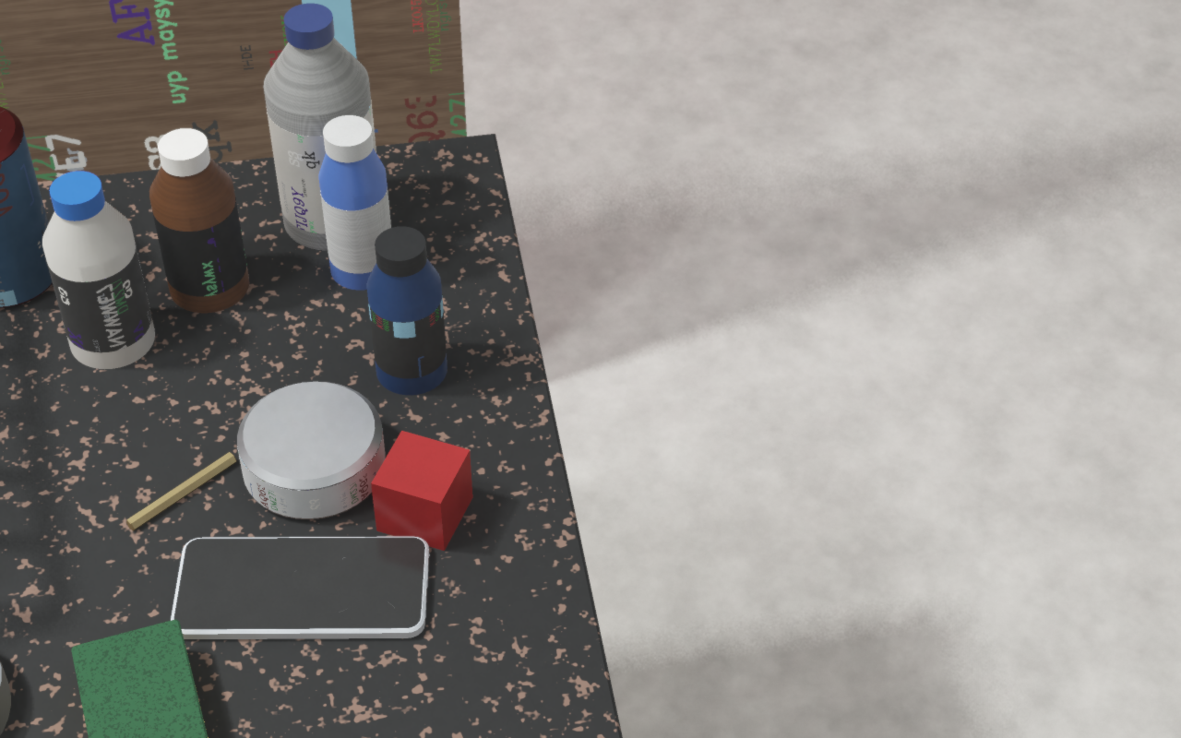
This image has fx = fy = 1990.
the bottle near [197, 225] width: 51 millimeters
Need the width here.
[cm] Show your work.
True size ≈ 5.1 cm, as given
Answer: 5.1 cm
